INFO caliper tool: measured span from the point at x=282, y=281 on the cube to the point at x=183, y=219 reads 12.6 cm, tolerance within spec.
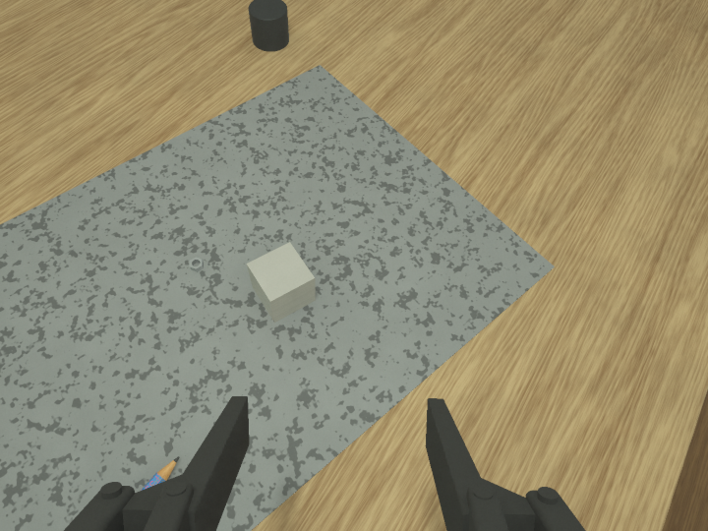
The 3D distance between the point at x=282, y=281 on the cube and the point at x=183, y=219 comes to 12.6 cm.
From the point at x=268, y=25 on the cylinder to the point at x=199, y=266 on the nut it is 27.9 cm.
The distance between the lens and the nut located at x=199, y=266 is 40.6 cm.
